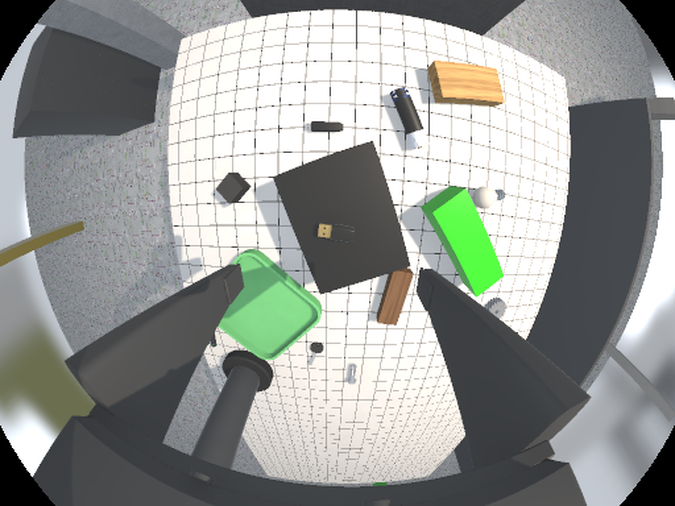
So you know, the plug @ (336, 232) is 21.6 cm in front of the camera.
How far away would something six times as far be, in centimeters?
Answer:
129.6
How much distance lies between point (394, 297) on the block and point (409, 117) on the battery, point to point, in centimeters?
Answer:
21.1
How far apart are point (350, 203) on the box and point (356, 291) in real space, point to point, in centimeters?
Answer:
13
